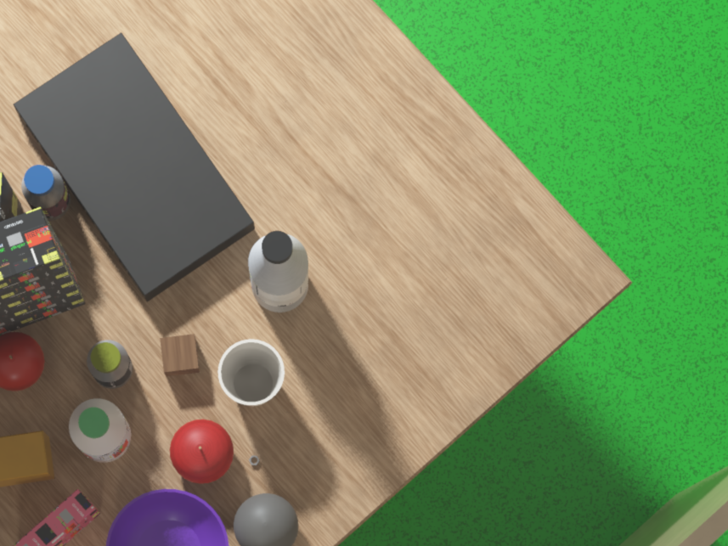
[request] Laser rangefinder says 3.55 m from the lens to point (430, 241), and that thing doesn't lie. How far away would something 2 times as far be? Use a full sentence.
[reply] That comes to 7.1 m.
